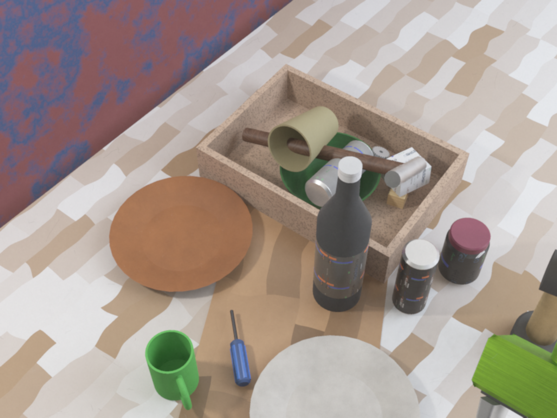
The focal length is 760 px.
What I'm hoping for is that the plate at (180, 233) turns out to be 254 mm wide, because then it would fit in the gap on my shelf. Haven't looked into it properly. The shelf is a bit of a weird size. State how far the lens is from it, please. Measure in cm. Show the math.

Actual span ≈ 23.3 cm
Edges: (109, 233), (252, 233)
Span in pixels = 252 - 109 = 143 px
Depth = focal length * actual span / span in pixels = 760 * 23.3 / 143 = 123.8 cm
